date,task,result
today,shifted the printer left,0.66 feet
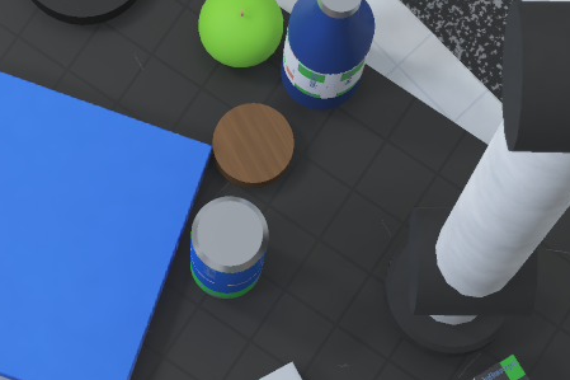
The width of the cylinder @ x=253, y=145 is 0.2 feet.
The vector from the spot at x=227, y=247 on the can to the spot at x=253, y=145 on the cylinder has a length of 0.5 feet.
